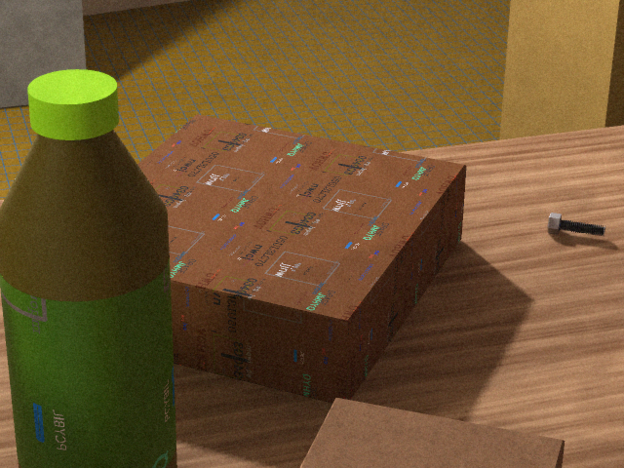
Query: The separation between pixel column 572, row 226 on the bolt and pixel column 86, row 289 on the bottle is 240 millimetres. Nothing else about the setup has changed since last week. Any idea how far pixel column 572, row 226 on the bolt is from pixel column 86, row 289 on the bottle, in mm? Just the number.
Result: 240
